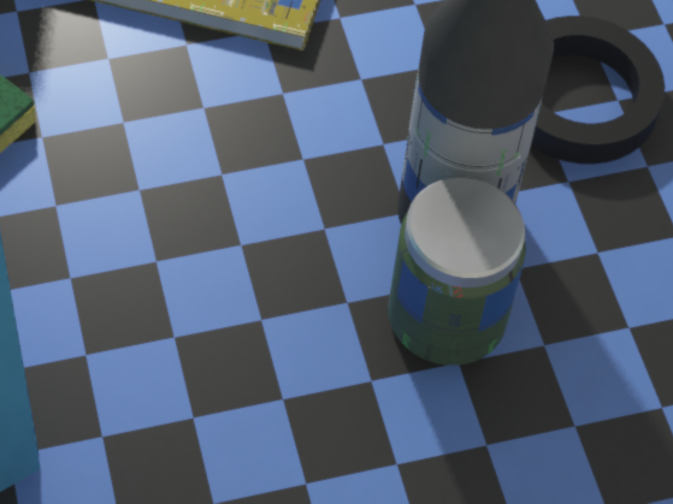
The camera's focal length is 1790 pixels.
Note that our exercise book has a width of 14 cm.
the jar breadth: 7.3 cm
